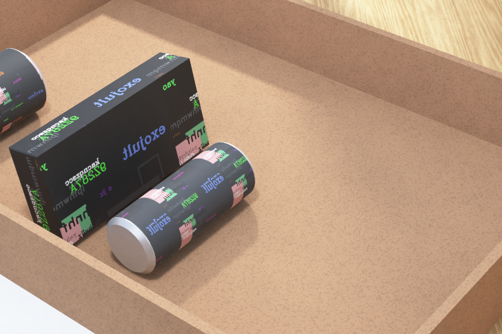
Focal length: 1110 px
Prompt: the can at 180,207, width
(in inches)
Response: about 2 in

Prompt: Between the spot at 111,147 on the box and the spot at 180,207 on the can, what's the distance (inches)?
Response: about 3.4 in

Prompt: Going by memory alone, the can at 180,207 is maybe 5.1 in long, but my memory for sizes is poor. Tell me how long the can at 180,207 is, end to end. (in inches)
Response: about 5.5 in

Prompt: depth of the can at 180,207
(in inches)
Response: about 35.2 in

